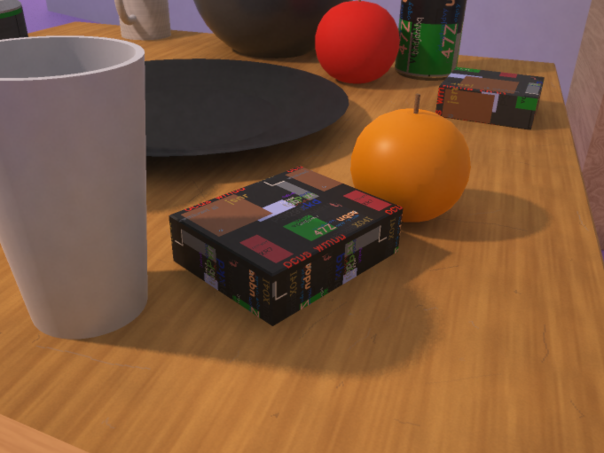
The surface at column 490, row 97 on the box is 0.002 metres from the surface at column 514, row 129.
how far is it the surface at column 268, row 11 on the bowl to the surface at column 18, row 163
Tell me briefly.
Roughly 0.472 metres.

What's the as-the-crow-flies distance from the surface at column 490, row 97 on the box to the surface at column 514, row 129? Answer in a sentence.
0.002 metres can't be right. It looks like about 0.033 metres.

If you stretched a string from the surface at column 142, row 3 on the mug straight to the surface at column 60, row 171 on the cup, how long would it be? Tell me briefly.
About 0.619 metres, straight-line.

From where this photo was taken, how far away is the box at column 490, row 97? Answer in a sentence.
That's 0.478 metres.

